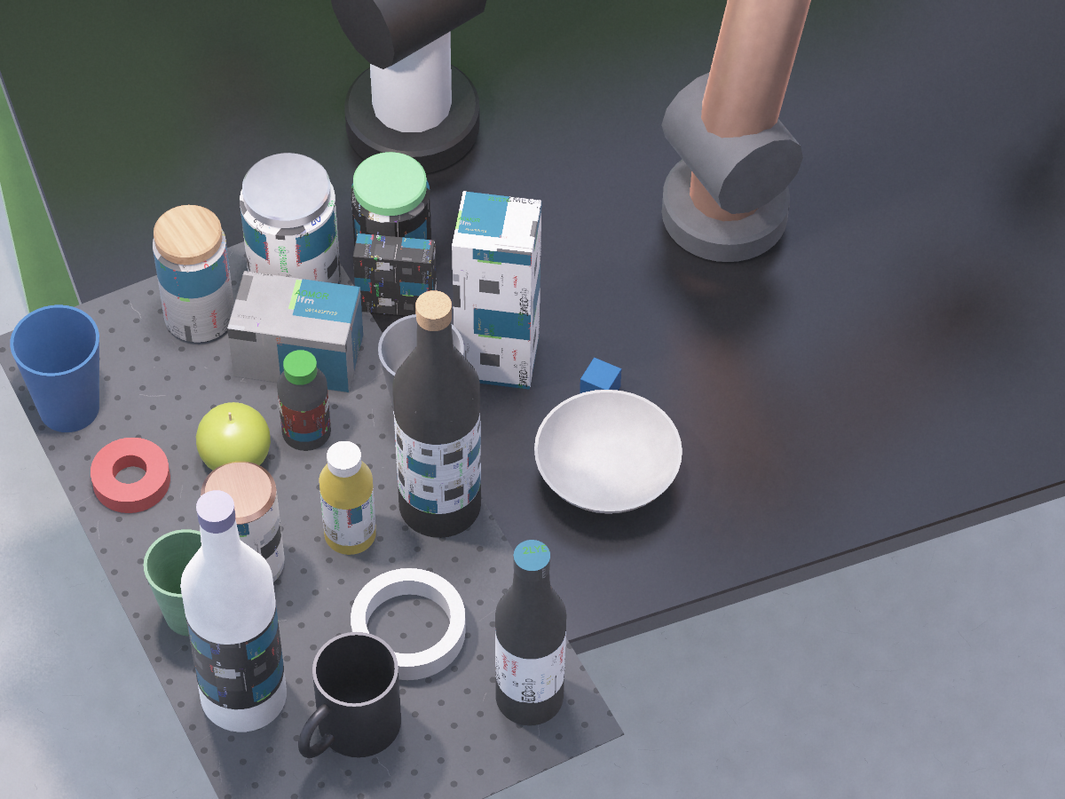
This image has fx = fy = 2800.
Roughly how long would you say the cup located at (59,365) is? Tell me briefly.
close to 0.12 m
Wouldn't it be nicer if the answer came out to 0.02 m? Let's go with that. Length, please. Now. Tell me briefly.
It's about 0.12 m long.
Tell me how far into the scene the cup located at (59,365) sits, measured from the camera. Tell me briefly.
I'd say 2.64 m.
